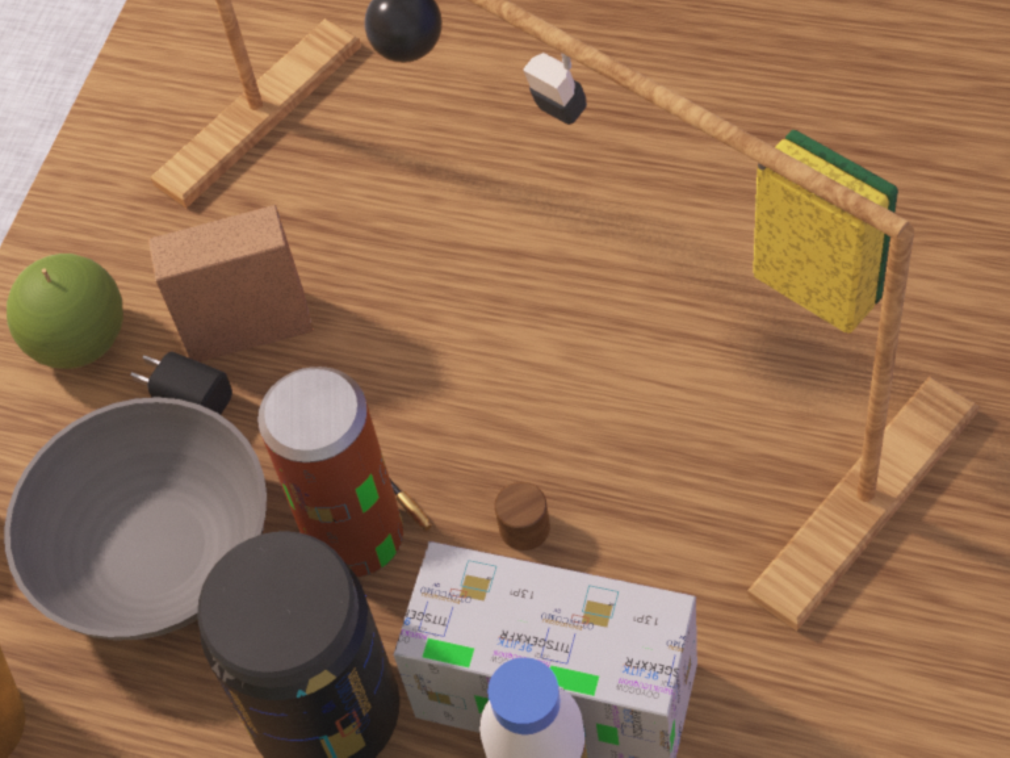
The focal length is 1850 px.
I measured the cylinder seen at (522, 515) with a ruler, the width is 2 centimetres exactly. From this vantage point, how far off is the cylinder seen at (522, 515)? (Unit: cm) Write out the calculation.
True size ≈ 2.0 cm (as stated)
Edges: (496, 520), (547, 512)
Size in the image = √((547 − 496)² + (520 − 512)²) = 52 px
Depth = focal length × true size ÷ size in the image = 1850 × 2.0 ÷ 52 = 71.2 cm
